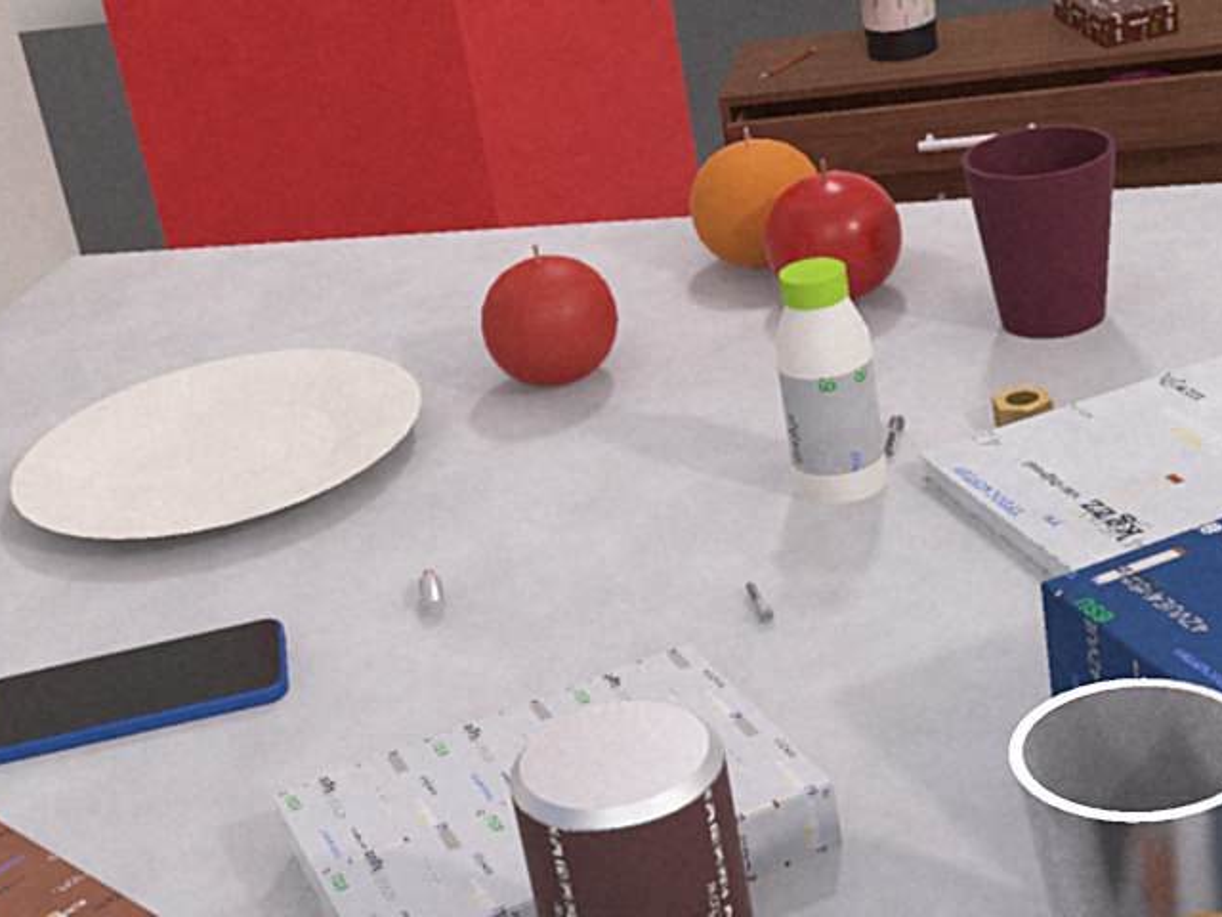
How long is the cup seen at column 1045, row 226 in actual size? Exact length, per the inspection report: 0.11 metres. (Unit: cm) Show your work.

True size ≈ 11.0 cm (your figure)
No estimate is needed, so the answer is 11.0 cm.
